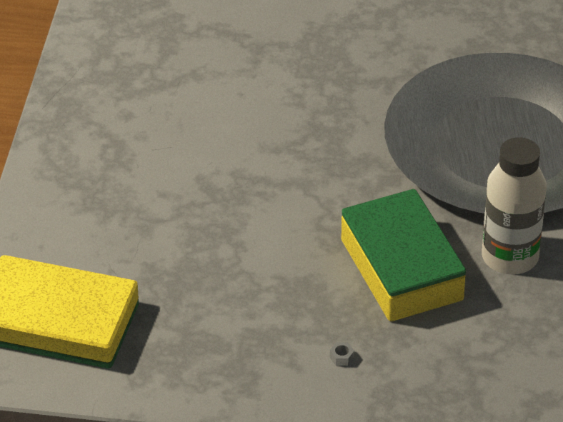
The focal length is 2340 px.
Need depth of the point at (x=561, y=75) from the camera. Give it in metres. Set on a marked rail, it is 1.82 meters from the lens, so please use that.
1.82

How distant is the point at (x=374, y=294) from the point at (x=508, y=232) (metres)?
0.1

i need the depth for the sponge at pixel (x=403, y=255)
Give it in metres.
1.66

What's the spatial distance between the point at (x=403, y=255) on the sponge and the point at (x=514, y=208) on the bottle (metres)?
0.09

